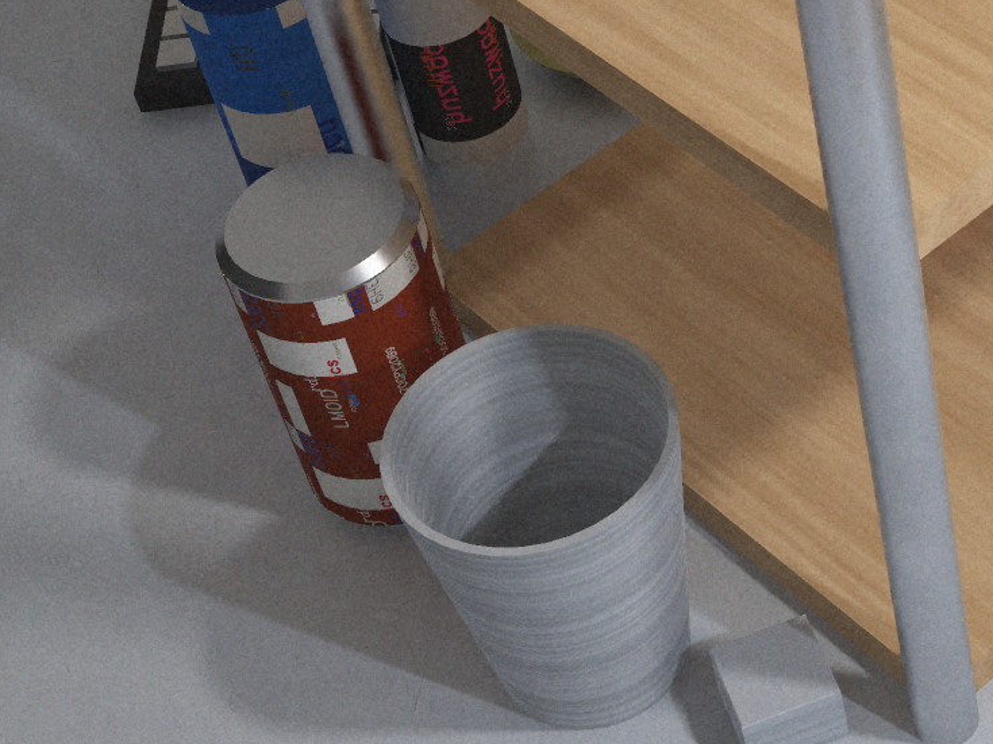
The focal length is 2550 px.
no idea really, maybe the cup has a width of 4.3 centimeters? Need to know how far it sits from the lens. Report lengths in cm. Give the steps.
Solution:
True size ≈ 8.3 cm
Opposite edges: (447, 594), (680, 450)
Apparent size = √((680 - 447)² + (594 - 450)²) = 274 px
Depth = focal length · true size / apparent size = 2550 · 8.3 / 274 = 77.2 cm
